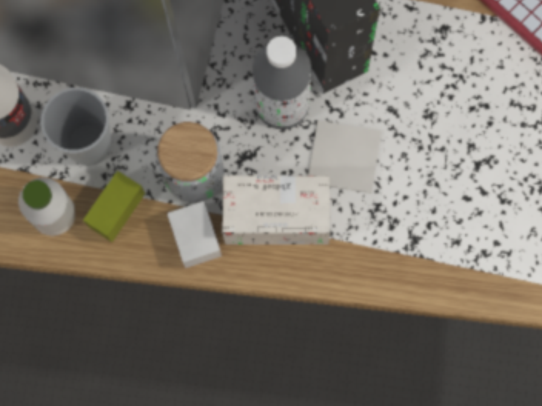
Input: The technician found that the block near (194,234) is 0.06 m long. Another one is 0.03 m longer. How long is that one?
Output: 0.09 m
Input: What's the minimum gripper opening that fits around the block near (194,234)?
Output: about 0.04 m
